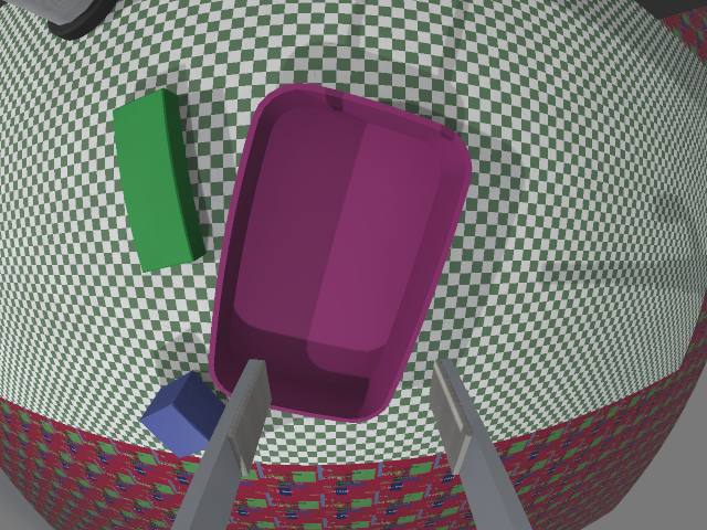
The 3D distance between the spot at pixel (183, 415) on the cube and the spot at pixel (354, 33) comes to 12.3 inches.
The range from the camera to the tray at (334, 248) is 8.6 inches.
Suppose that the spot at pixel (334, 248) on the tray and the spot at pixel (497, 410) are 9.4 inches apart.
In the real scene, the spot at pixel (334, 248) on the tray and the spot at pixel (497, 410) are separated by 9.4 inches, point to point.
